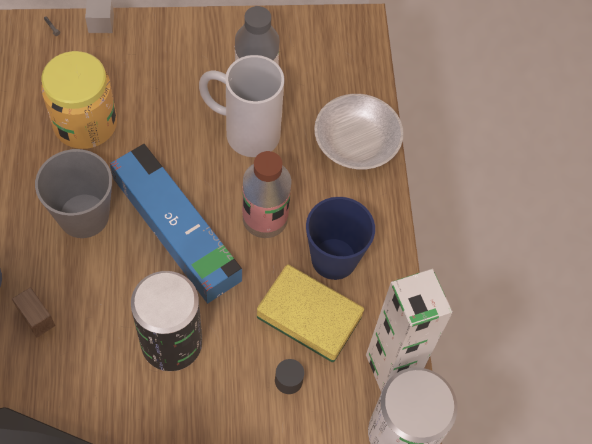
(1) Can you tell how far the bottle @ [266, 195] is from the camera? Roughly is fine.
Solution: 1.06 metres
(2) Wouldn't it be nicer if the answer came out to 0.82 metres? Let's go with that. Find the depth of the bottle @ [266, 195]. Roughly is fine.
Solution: 1.06 metres
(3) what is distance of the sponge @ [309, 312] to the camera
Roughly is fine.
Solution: 1.07 metres
